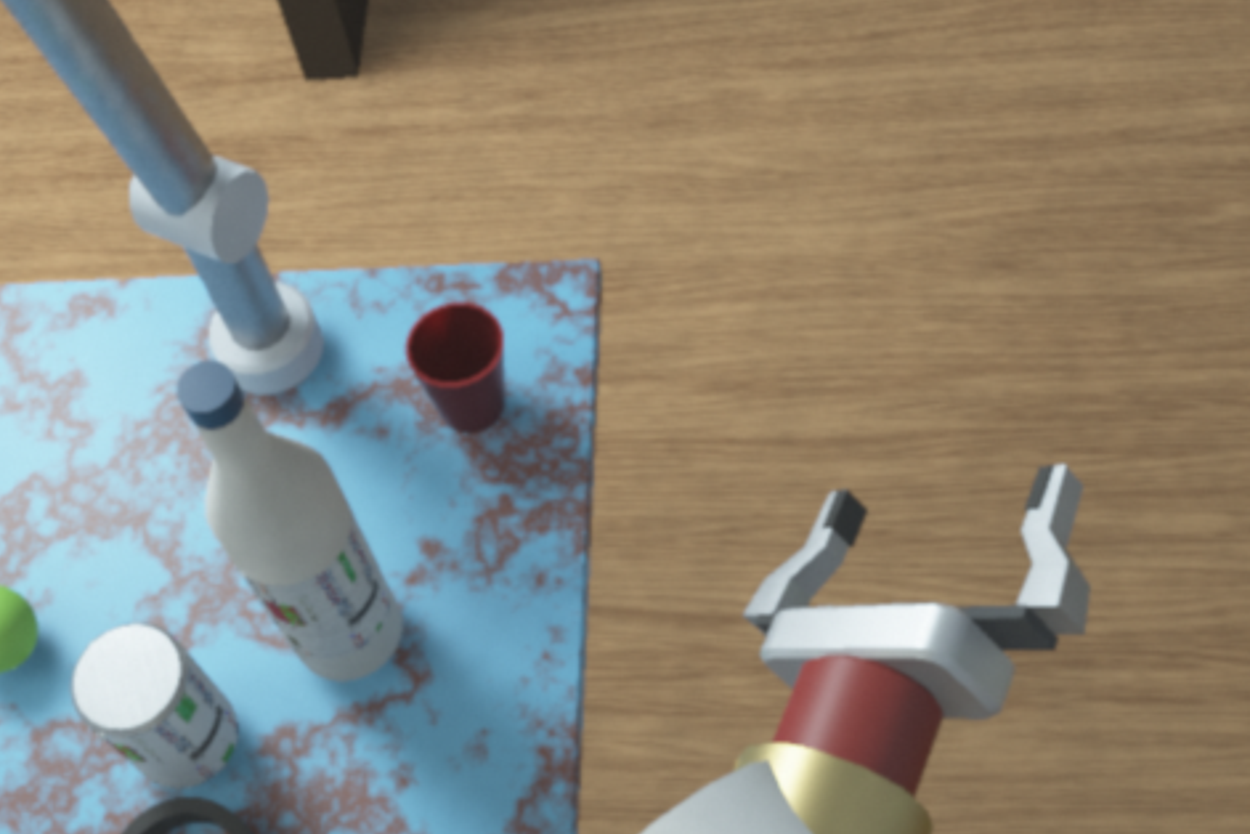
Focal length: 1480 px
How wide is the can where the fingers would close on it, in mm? Roughly 69 millimetres
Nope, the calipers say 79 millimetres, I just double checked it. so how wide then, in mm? 79 millimetres
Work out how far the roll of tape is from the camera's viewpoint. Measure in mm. Roughly 1084 millimetres
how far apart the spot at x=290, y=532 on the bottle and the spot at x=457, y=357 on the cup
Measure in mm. Roughly 327 millimetres
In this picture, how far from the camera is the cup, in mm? Roughly 1192 millimetres
